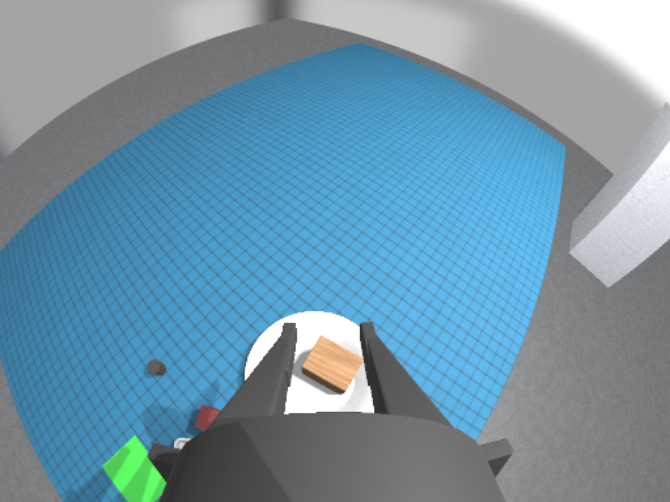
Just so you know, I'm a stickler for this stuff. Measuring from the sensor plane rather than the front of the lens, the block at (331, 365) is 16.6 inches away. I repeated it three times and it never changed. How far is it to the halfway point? 8.3 inches.
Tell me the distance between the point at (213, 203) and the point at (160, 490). 25 inches.
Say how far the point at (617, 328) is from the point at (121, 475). 120.9 inches.
